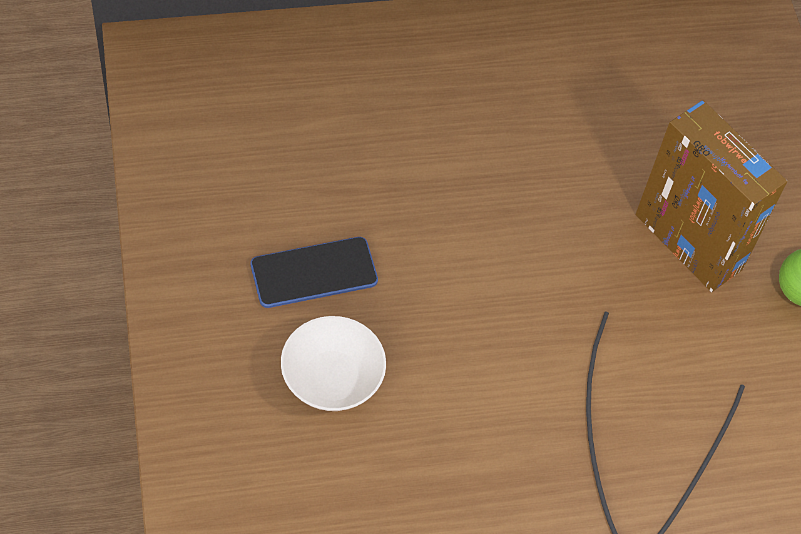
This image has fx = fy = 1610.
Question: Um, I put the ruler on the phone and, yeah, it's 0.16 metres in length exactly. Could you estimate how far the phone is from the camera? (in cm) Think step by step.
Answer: Real size = 16.0 cm (from the question)
Opposite edges: (255, 283), (372, 260)
Size in pixels = sqrt((372 - 255)**2 + (283 - 260)**2) = 119 px
Distance = focal length * real size / size in pixels = 1610 * 16.0 / 119 = 216.5 cm
